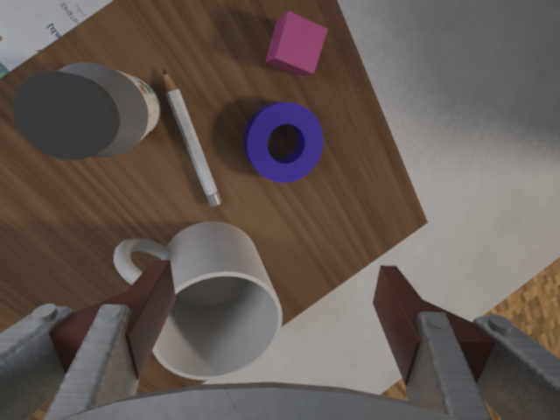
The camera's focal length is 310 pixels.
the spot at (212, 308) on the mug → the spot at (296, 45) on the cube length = 236 millimetres
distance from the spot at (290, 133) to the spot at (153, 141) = 112 millimetres
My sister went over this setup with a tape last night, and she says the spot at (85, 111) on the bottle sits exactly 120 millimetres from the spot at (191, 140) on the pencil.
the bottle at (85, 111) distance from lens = 100 millimetres
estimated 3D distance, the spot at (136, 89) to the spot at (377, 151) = 204 millimetres
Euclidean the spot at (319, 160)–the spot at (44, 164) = 201 millimetres
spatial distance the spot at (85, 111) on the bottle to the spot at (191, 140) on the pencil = 120 millimetres
